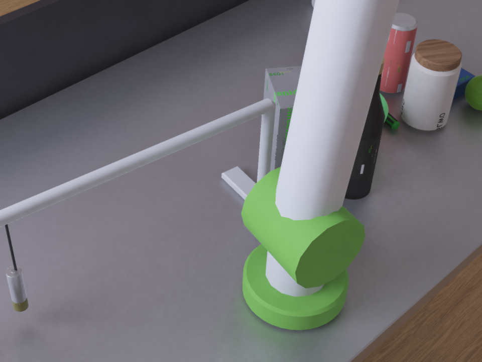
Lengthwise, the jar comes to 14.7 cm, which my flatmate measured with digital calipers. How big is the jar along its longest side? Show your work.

Physical span: about 14.7 cm (given)
There's nothing to calculate: the length is 14.7 cm.
